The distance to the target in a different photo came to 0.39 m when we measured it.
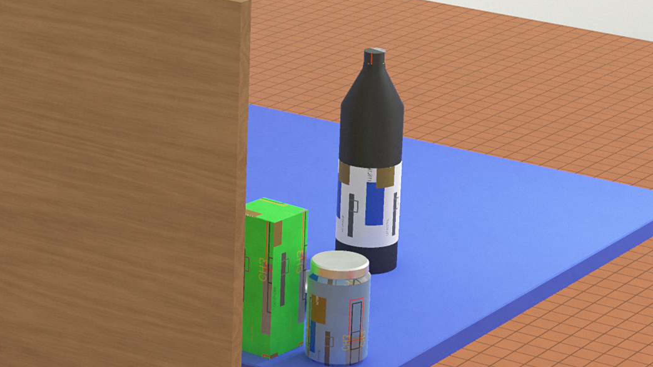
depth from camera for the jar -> 3.37 m.
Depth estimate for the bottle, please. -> 3.69 m.
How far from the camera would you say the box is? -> 3.39 m.
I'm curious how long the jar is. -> 0.15 m.
